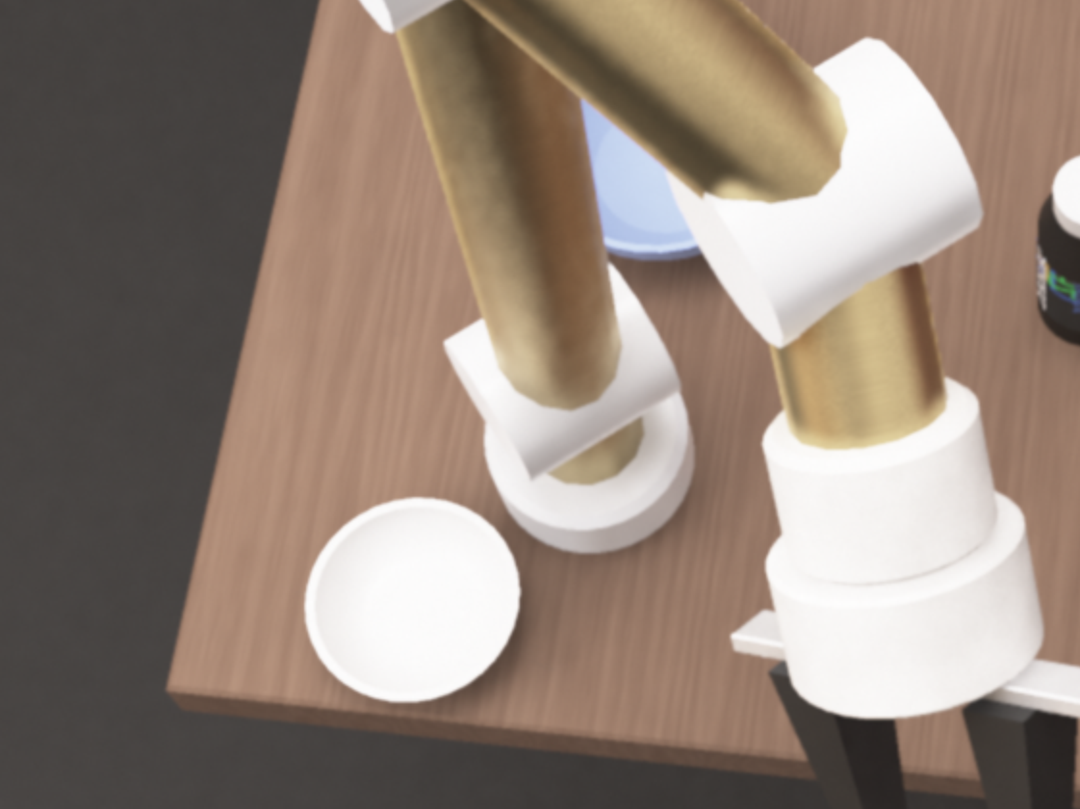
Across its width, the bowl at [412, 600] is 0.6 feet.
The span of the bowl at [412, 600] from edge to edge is 0.6 feet.
